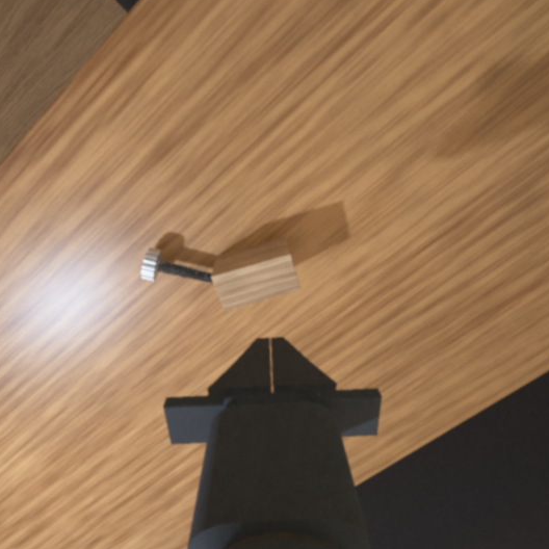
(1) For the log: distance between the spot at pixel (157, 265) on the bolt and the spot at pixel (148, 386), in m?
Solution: 0.154 m
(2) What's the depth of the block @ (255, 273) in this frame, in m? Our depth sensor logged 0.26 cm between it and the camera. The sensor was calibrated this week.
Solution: That 0.26 cm doesn't fit this picture. I'd estimate 0.261 m.
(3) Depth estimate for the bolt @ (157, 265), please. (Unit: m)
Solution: 0.286 m
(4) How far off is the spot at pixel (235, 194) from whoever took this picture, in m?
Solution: 0.287 m
